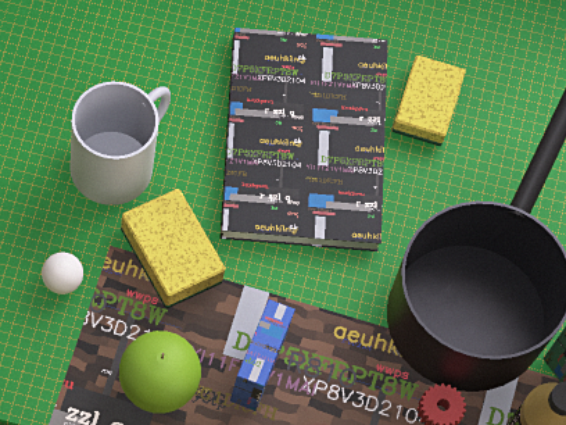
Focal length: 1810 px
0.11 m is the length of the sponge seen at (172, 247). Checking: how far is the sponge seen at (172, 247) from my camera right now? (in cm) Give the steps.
Physical span ≈ 11.0 cm (from the question)
Edge pixels: (147, 203), (198, 293)
Apparent span = √((198 - 147)² + (293 - 203)²) = 103 px
Depth = focal length · physical span / apparent span = 1810 · 11.0 / 103 = 193.3 cm
